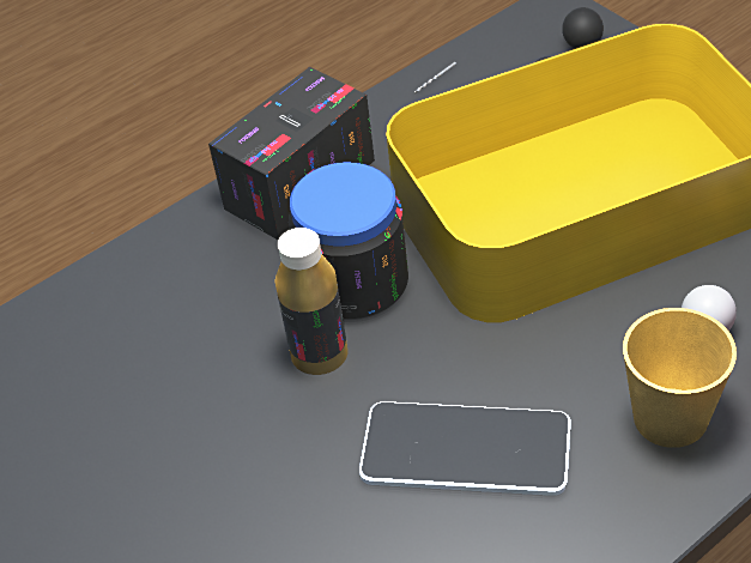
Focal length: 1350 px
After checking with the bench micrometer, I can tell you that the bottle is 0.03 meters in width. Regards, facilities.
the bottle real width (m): 0.03
